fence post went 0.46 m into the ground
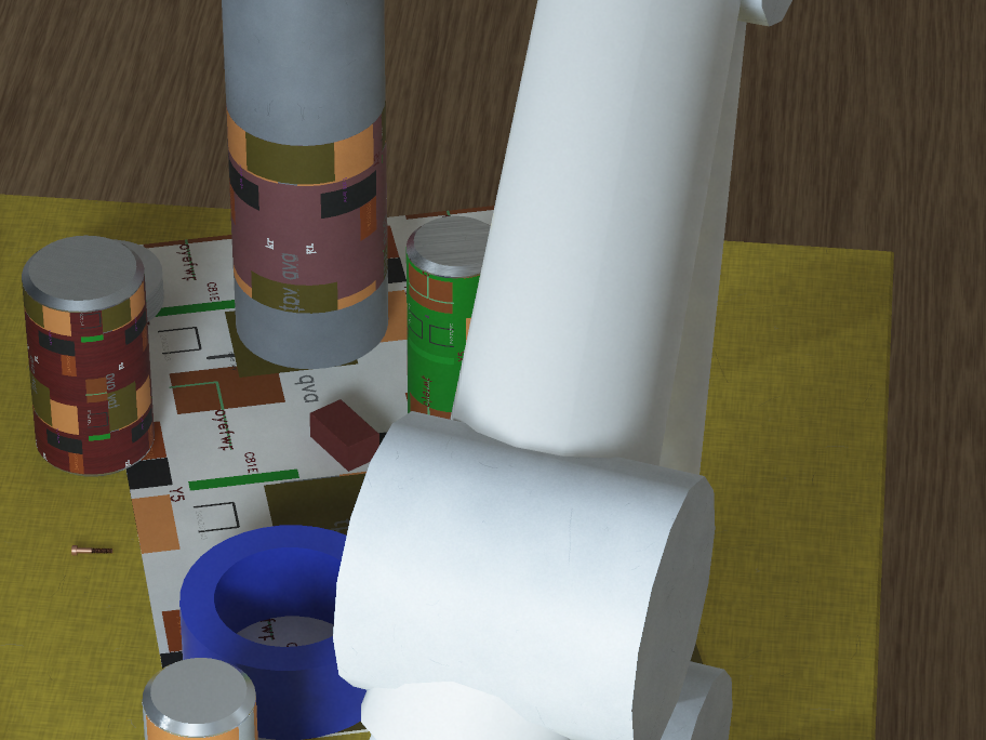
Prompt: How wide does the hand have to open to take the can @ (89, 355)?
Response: about 0.07 m

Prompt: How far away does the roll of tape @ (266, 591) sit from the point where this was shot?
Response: about 2.05 m

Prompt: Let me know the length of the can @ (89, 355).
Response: about 0.13 m

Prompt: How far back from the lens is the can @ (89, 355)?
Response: about 2.1 m

